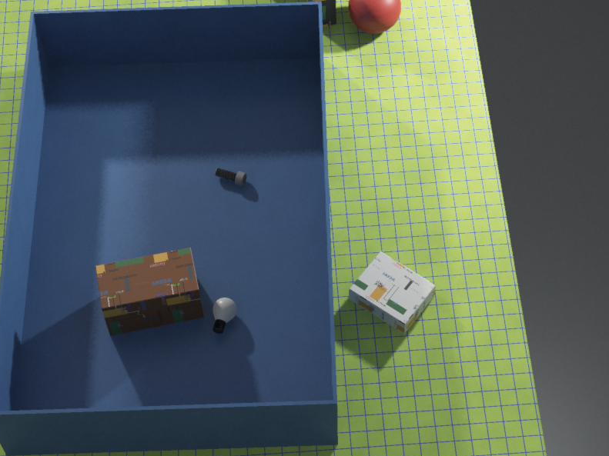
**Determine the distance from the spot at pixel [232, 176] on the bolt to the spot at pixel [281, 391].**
0.32 metres

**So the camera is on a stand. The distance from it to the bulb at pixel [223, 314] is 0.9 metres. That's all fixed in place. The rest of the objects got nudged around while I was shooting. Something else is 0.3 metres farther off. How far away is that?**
1.2 metres

